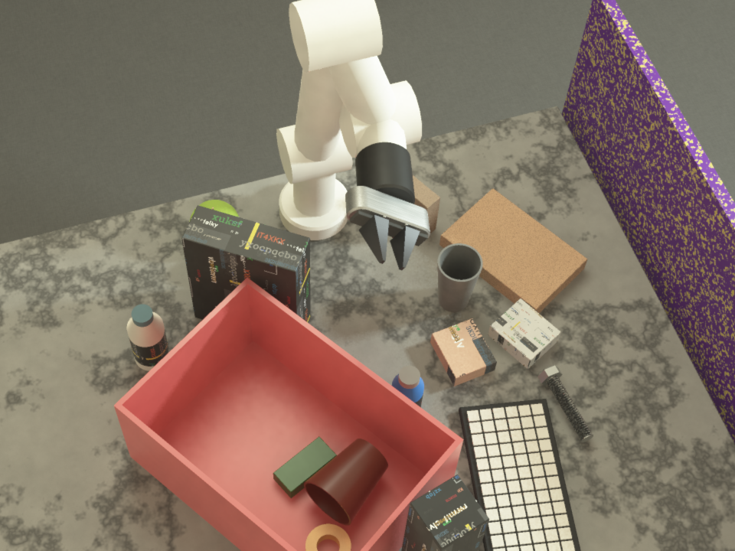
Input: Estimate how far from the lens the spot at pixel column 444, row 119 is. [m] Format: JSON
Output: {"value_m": 3.02}
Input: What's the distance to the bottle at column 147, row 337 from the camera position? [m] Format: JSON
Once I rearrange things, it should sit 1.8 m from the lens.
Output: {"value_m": 1.75}
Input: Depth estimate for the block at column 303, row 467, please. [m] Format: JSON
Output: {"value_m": 1.73}
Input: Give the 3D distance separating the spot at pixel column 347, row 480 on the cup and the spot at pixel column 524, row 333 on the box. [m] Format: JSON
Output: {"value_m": 0.38}
